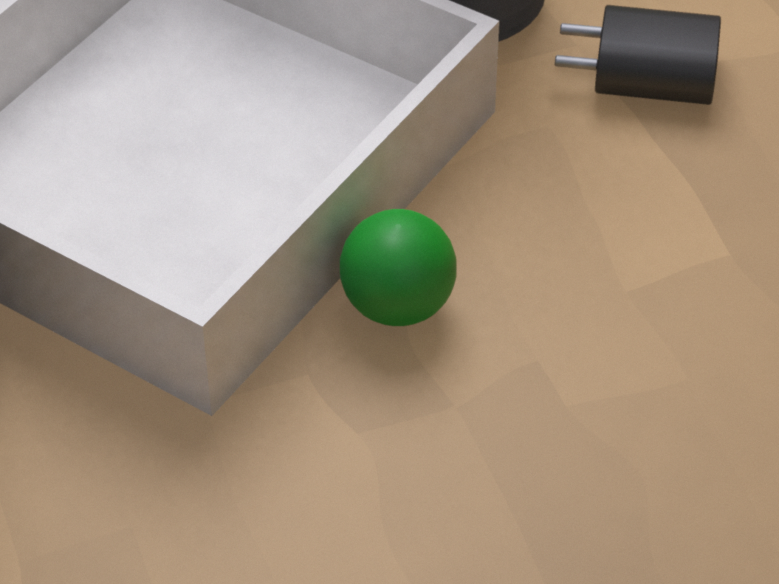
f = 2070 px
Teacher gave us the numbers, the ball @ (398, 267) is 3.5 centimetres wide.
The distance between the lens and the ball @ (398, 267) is 61 centimetres.
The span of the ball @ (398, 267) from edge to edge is 3.5 centimetres.
